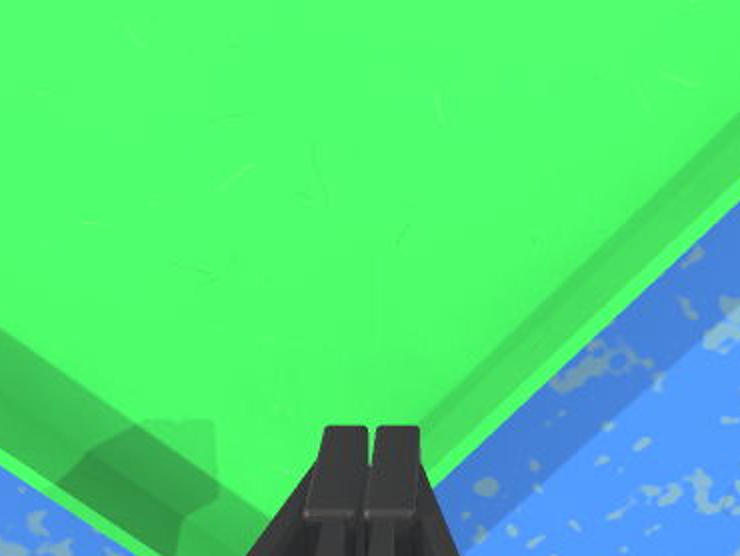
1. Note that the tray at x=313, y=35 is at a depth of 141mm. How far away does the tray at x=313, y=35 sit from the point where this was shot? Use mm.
141mm
